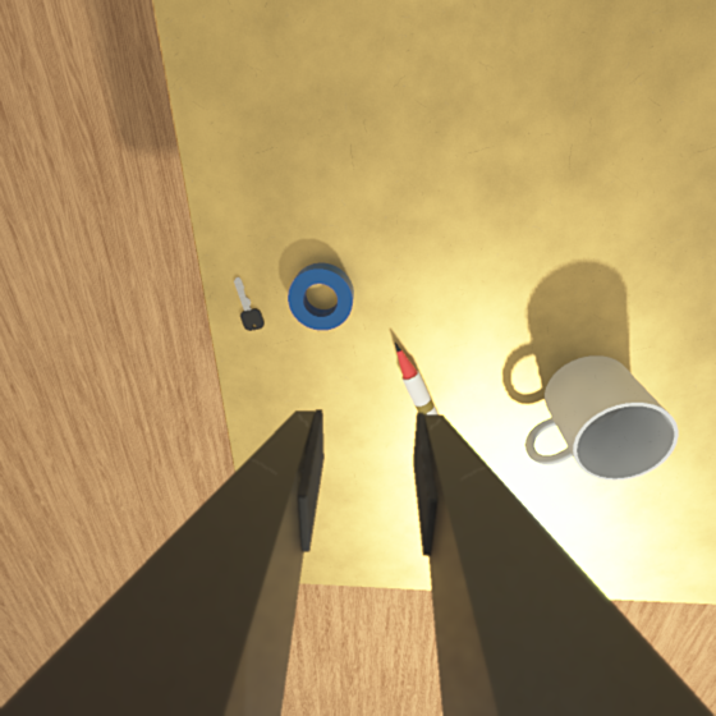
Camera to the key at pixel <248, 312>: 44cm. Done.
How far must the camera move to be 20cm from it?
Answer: 24cm.
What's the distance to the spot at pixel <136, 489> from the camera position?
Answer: Around 148cm.
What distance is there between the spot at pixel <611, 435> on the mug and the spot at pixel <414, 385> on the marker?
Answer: Around 20cm.
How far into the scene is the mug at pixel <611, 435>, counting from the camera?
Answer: Around 45cm.
